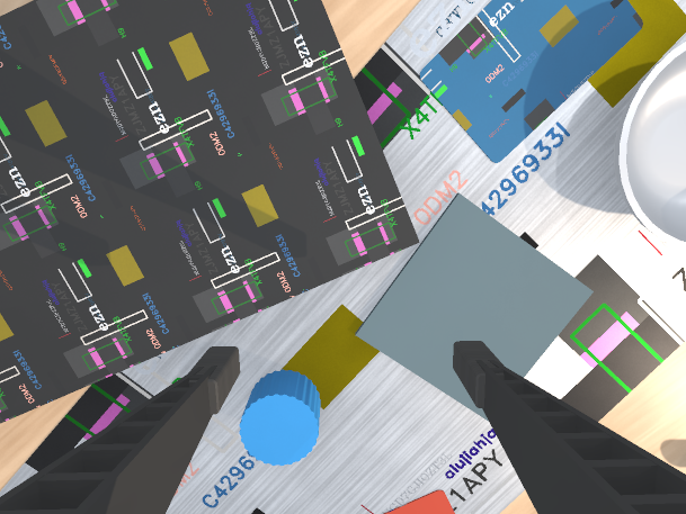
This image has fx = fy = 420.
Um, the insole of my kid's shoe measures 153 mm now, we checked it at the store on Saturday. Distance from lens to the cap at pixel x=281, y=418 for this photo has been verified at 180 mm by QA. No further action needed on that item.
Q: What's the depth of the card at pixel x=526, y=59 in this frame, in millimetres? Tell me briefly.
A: 176 mm from the camera.
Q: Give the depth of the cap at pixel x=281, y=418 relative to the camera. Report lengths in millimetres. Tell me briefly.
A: I'll go with the given 180 mm.
